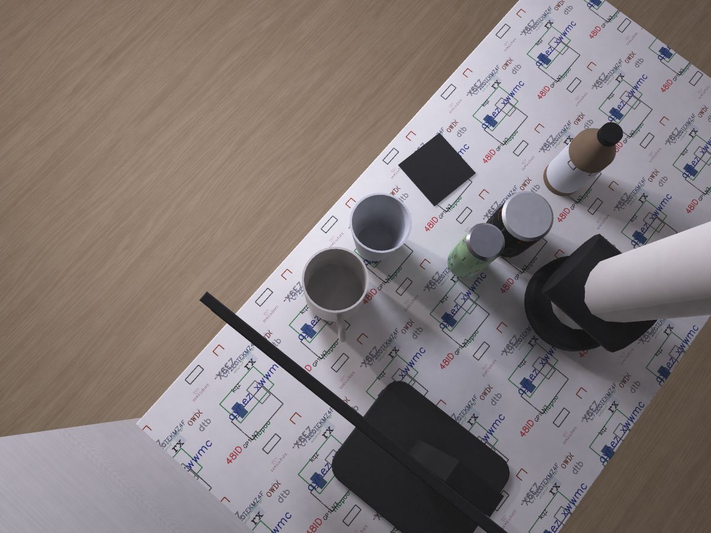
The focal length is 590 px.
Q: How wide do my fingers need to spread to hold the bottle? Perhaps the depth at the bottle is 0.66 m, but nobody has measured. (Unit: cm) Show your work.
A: Depth ≈ 84.2 cm
Endpoints: (569, 143), (599, 172)
Size in the image = √((599 − 569)² + (172 − 143)²) = 42 px
Actual size = depth × size in the image / focal length = 84.2 × 42 / 590 = 6.0 cm
